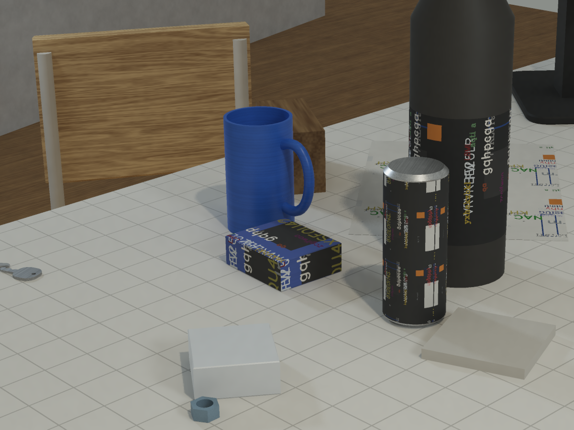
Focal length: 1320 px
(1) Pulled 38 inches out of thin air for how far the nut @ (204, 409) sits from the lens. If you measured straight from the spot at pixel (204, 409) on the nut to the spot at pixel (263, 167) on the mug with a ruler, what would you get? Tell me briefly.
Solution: Close to 14.1 inches.
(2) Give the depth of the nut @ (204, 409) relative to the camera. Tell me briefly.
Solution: About 37.4 inches.
